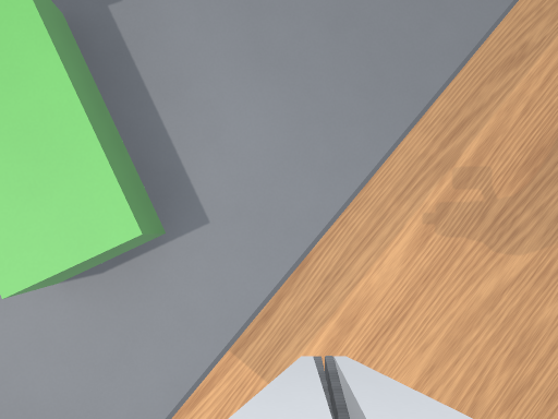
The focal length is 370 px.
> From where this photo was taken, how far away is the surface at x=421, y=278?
Approx. 0.855m.
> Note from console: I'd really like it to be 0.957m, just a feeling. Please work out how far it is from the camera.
Approx. 0.855m.
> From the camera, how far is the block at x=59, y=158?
Approx. 0.1m.
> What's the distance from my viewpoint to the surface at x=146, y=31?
Approx. 0.132m.
